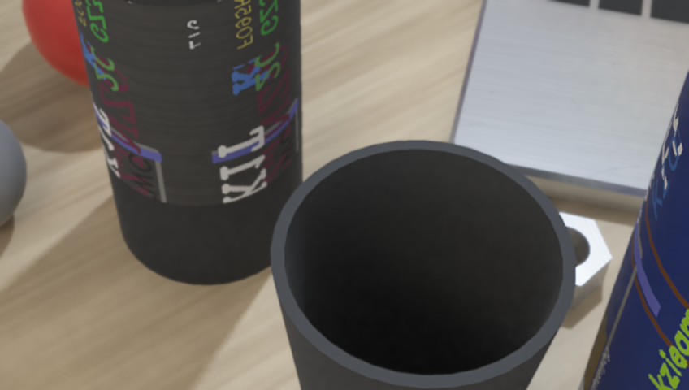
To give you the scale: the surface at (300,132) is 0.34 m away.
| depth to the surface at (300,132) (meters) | 0.34 |
